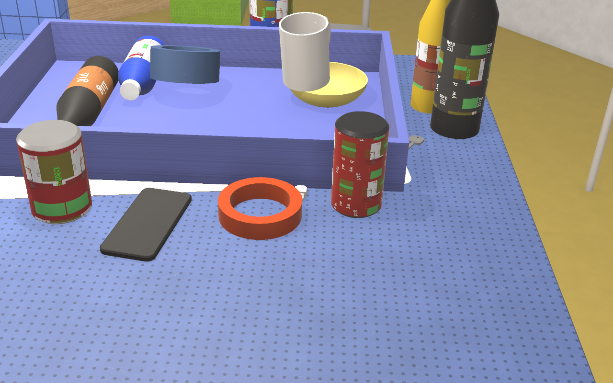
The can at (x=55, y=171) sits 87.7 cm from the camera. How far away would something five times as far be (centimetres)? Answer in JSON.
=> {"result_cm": 438.5}
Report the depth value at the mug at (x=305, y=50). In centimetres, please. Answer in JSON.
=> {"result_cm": 111.9}
